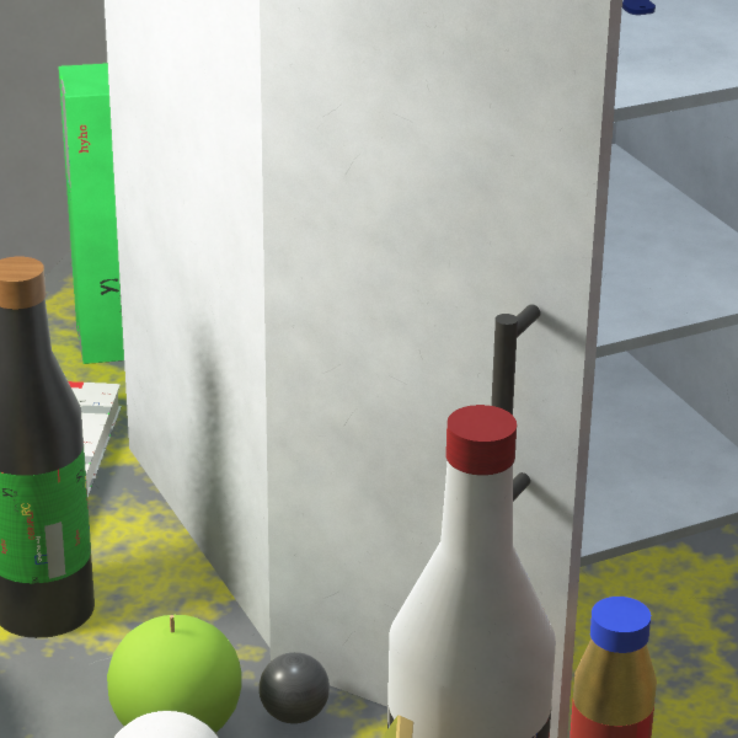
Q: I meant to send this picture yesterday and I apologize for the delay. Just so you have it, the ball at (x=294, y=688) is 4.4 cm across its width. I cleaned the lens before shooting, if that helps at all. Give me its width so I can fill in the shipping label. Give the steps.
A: Physical size ≈ 4.4 cm (as stated)
No estimate is needed, so the answer is 4.4 cm.
